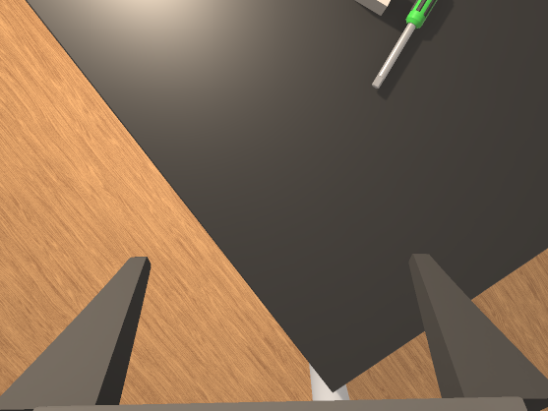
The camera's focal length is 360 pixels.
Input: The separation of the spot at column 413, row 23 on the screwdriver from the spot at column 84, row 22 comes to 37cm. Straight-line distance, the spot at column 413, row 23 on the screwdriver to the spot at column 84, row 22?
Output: 37cm
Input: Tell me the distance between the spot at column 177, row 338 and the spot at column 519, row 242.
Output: It comes to 115.6cm.
